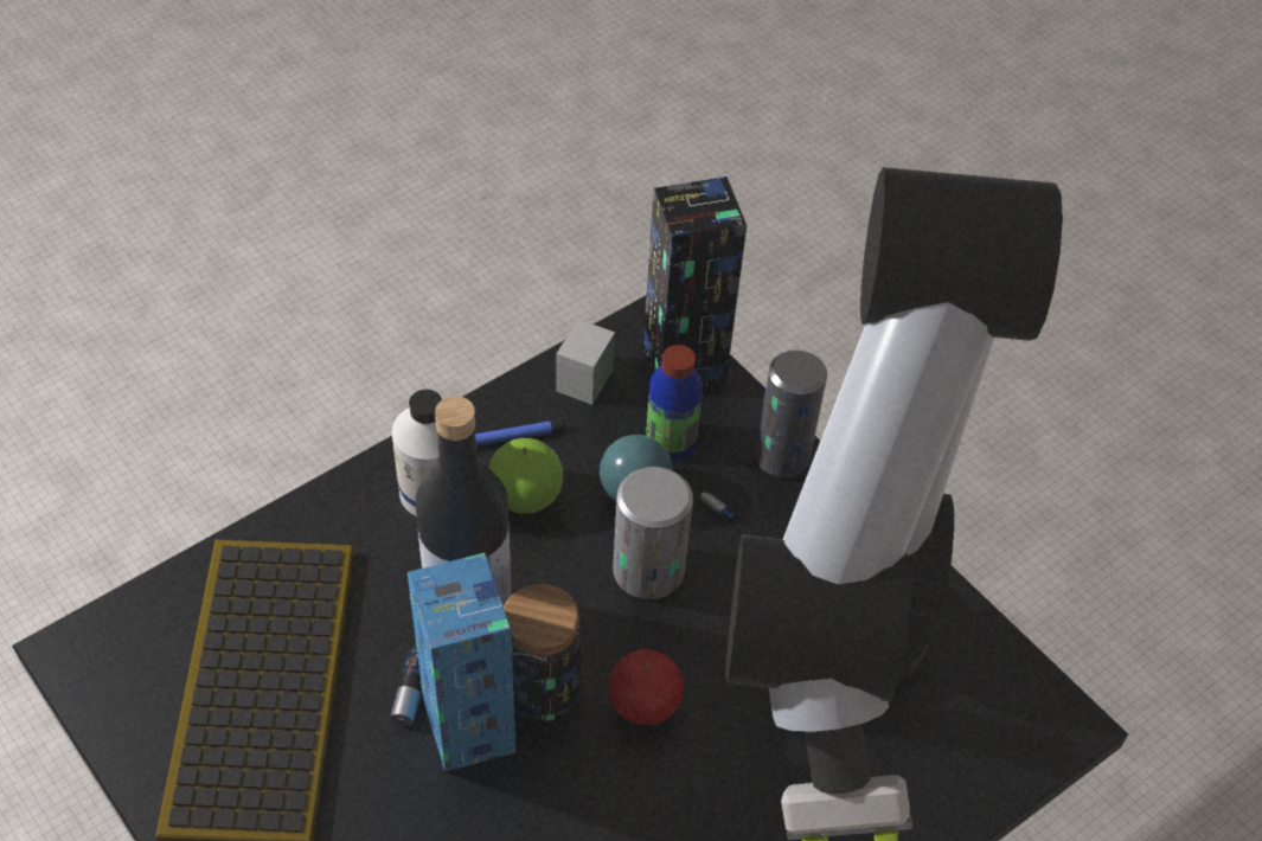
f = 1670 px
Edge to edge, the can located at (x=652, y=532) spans 0.06 metres.
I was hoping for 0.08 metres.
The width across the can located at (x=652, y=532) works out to 0.06 metres.
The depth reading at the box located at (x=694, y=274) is 1.54 metres.
